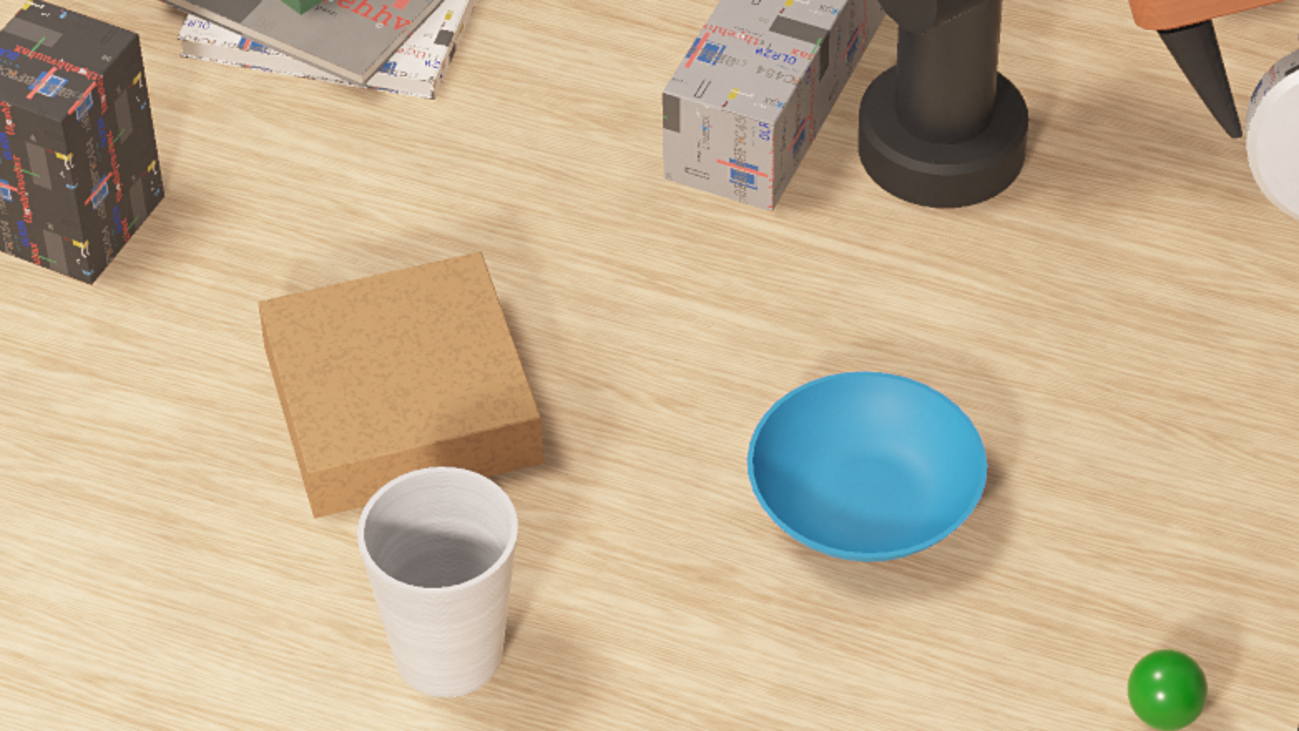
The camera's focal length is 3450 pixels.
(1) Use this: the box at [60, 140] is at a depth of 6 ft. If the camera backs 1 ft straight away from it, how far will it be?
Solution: 7 ft.
